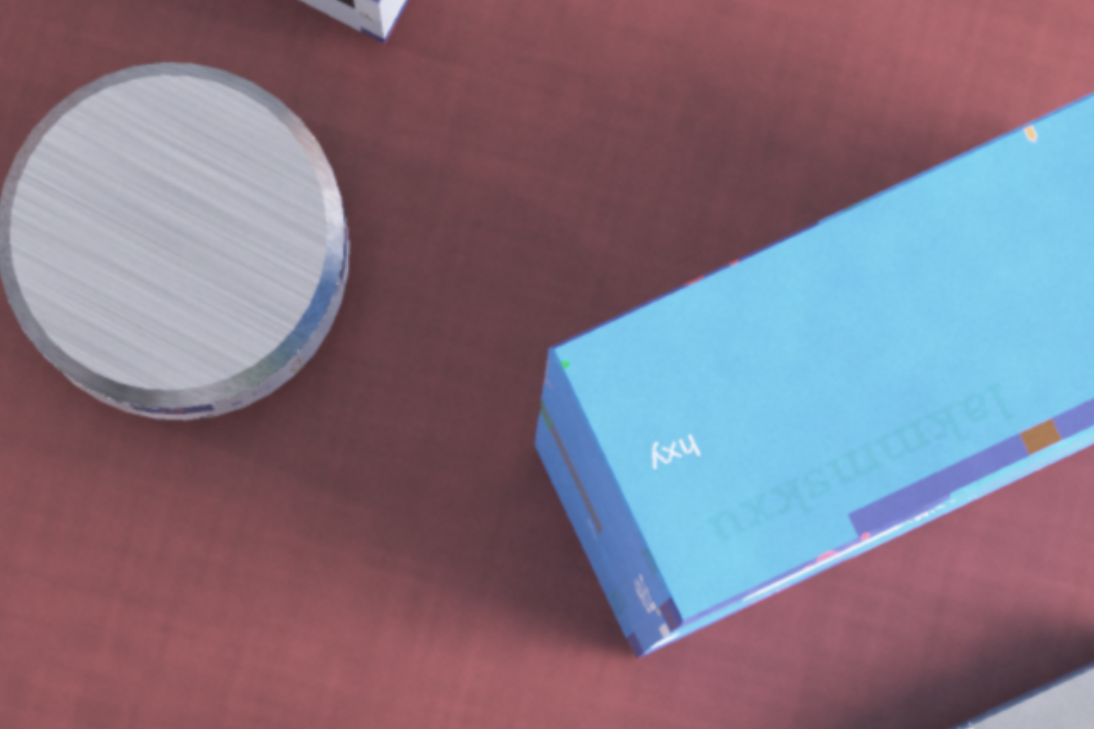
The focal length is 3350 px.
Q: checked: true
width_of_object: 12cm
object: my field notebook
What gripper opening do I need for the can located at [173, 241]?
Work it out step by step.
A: Depth ~ 81.4 cm
Edges: (48, 113), (300, 366)
Span in pixels = sqrt((300 - 48)**2 + (366 - 113)**2) = 357 px
Physical span = depth * span in pixels / focal length = 81.4 * 357 / 3350 = 8.7 cm
